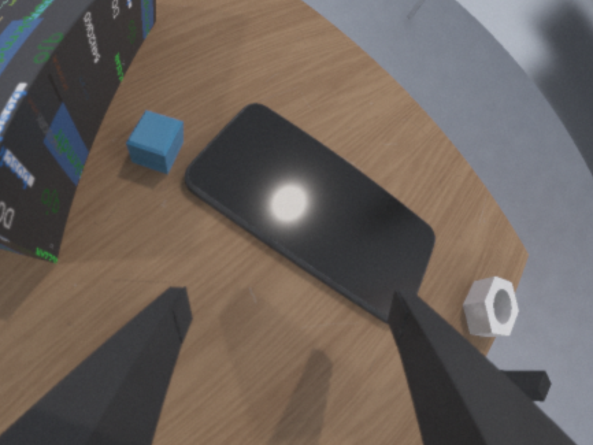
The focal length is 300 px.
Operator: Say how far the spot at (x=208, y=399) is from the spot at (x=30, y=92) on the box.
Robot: 149 millimeters
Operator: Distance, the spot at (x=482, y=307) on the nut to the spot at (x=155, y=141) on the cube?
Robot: 213 millimeters
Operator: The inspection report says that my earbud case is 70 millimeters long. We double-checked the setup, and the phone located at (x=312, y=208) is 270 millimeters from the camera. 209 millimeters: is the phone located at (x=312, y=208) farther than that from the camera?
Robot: Yep
